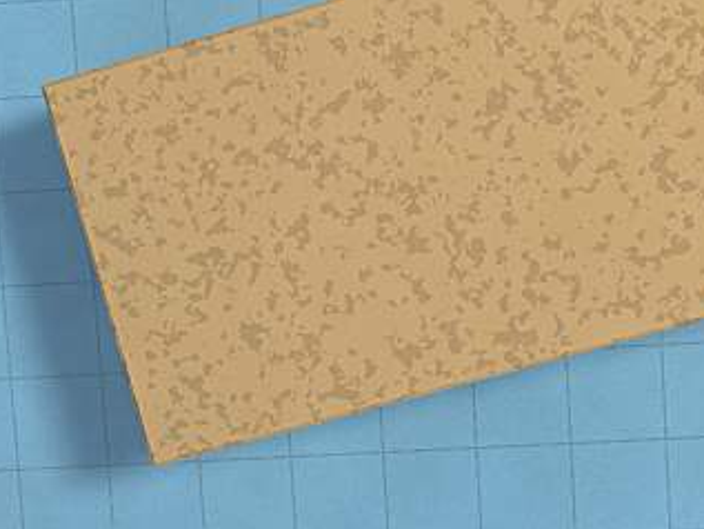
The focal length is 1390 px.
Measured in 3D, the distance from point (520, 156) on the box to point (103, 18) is 91 mm.
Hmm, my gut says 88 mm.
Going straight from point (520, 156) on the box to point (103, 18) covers 91 mm.
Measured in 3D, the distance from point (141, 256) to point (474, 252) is 58 mm.
